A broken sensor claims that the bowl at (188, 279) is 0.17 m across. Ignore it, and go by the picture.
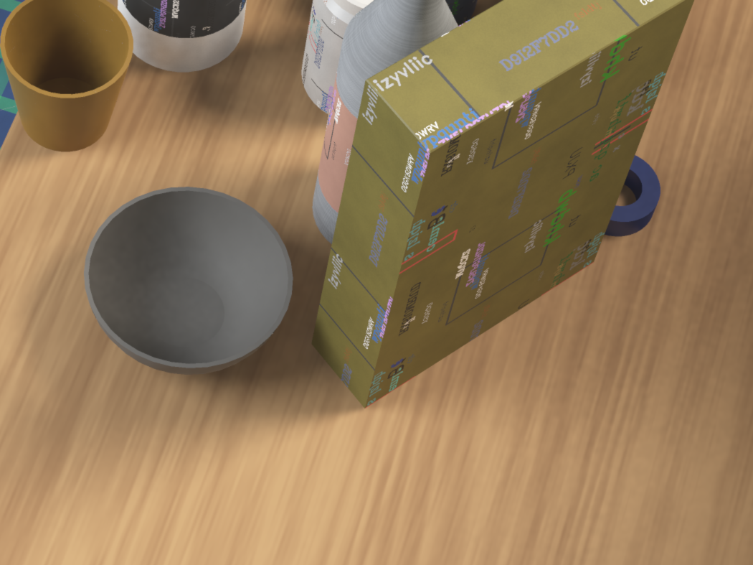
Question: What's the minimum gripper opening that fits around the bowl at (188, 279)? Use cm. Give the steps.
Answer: Depth ≈ 160.8 cm
Edge pixels: (118, 209), (258, 348)
Size in the image = √((258 − 118)² + (348 − 209)²) = 197 px
Focal length ≈ 2520 px
Actual size = depth × size in the image ÷ focal length = 160.8 × 197 ÷ 2520 = 12.6 cm
